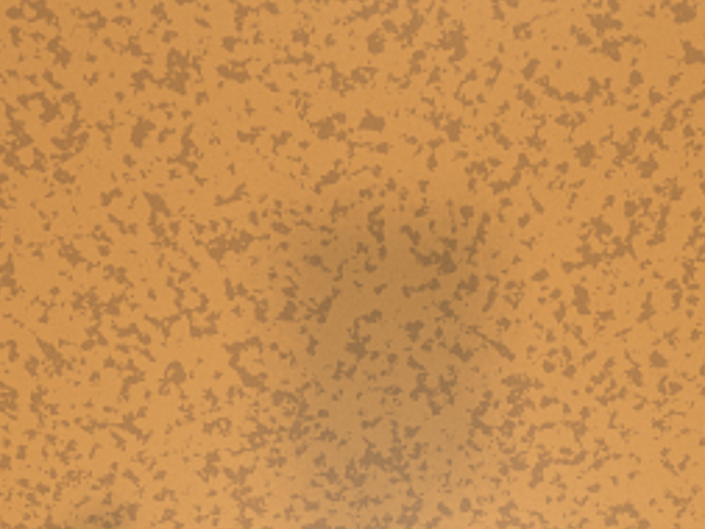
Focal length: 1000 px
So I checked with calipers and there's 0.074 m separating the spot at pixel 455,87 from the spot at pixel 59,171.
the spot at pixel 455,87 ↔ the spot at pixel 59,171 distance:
0.074 m.
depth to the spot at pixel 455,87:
0.181 m.
